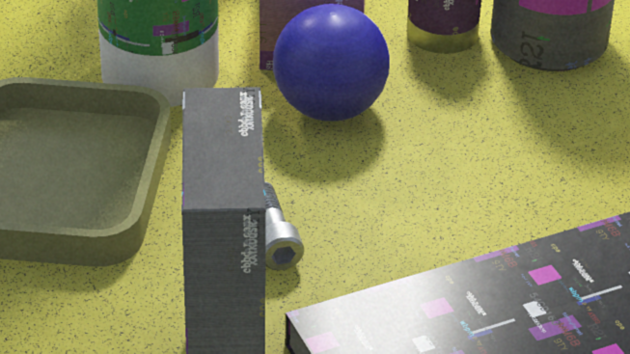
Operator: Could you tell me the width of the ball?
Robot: Maybe 2.8 inches.
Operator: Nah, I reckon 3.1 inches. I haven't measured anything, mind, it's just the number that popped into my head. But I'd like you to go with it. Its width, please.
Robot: That'd be about 2.8 inches.
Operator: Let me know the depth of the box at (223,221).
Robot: Roughly 30.7 inches.
